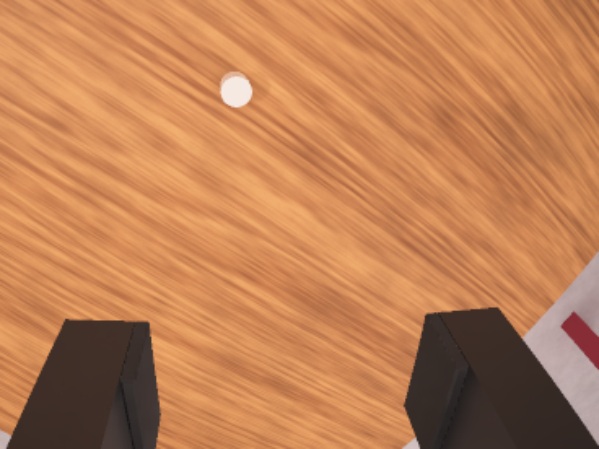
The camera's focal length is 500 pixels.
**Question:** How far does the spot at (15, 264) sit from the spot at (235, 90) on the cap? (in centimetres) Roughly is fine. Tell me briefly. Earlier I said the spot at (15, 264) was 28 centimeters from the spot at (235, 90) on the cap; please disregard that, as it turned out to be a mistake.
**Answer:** Straight line: 24 centimeters.

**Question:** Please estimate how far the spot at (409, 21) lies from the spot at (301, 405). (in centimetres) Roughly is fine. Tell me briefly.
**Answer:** Estimated: 36 centimeters.

